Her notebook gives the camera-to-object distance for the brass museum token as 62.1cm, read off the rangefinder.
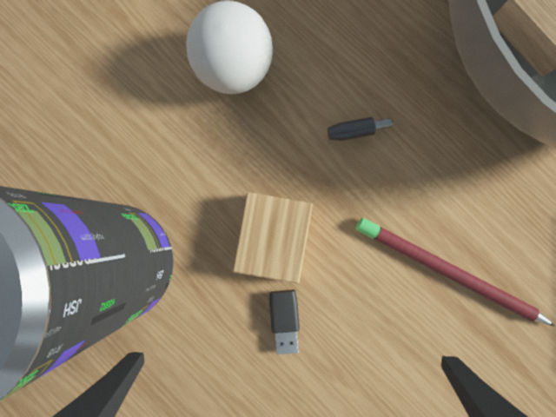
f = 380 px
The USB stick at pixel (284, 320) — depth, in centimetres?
20.6 cm
